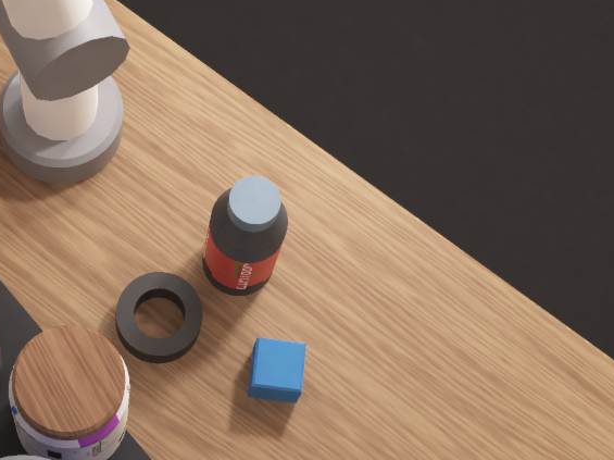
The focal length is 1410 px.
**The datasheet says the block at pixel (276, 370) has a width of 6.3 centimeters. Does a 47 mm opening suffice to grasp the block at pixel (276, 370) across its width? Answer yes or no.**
No.

